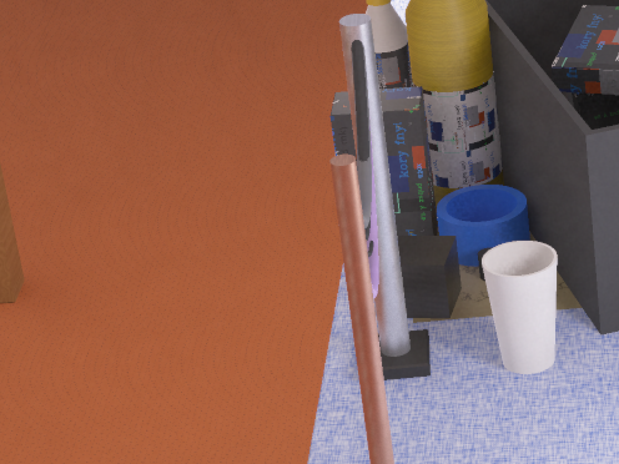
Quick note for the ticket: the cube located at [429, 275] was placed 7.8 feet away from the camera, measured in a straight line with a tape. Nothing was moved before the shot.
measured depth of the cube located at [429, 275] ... 7.8 feet
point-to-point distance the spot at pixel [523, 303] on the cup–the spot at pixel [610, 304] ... 0.4 feet
